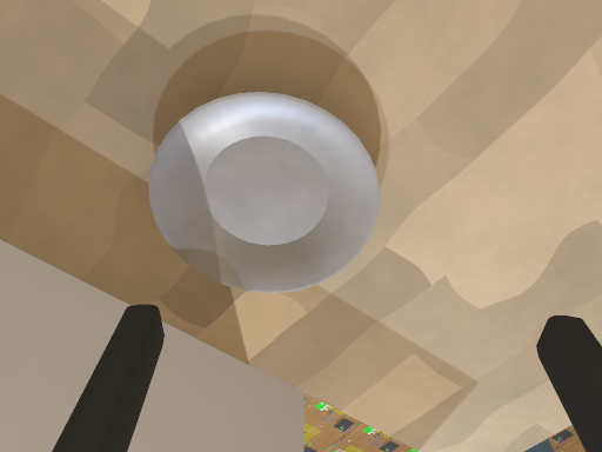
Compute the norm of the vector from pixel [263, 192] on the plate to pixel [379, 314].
Approximately 0.155 meters

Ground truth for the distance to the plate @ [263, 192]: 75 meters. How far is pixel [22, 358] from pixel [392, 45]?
Approximately 0.664 meters

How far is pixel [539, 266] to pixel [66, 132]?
Approximately 0.368 meters

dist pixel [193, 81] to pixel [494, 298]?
Approximately 0.293 meters

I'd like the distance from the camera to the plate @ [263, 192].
About 0.345 meters, going by the photo. Is 75 meters a typo?

